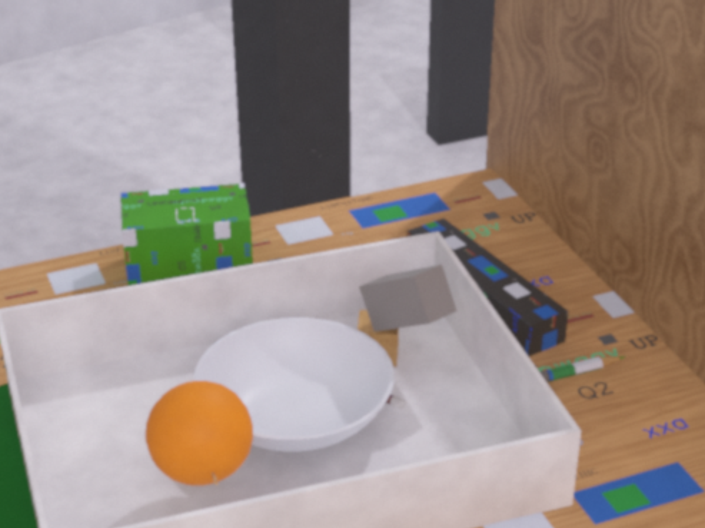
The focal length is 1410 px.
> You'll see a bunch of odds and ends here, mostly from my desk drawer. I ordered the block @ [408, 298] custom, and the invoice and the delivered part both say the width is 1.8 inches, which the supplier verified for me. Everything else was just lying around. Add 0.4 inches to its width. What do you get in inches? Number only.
2.2
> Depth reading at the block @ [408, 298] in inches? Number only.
45.5
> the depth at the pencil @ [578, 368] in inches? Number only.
47.9
